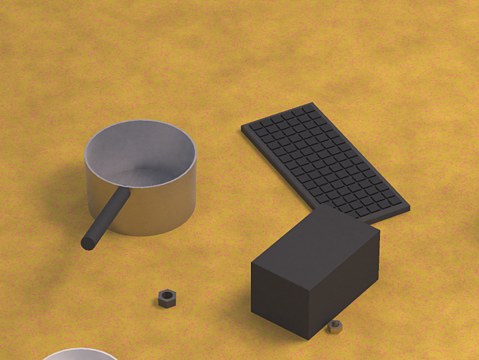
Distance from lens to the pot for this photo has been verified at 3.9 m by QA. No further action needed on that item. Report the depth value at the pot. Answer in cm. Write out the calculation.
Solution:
Depth ≈ 390.0 cm (from the question)
So the depth is 390.0 cm.
